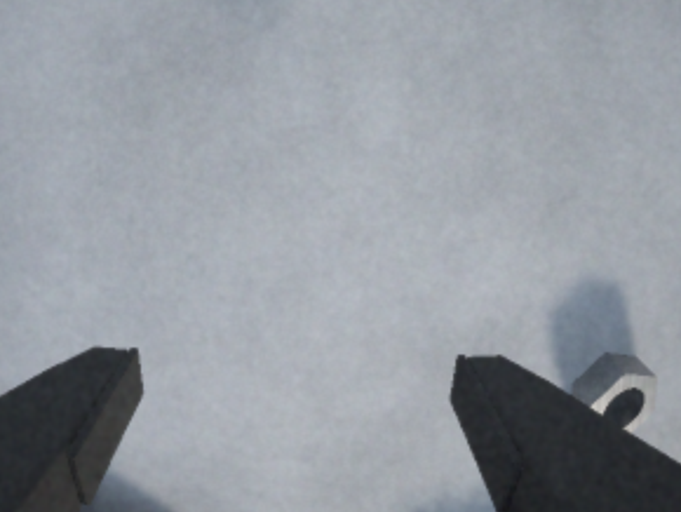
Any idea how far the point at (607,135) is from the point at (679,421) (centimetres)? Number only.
12.4

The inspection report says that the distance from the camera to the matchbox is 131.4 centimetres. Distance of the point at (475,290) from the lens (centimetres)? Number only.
13.9

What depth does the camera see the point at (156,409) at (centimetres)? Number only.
14.6

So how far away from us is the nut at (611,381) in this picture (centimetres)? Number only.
14.2

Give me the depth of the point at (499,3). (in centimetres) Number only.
11.3

